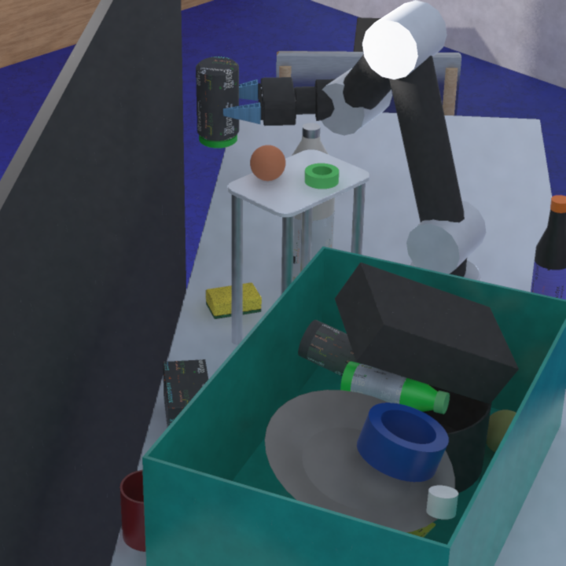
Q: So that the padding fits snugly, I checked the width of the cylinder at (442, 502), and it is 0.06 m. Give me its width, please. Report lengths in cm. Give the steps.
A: True size = 6.0 cm (as stated)
There's nothing to calculate: the width is 6.0 cm.
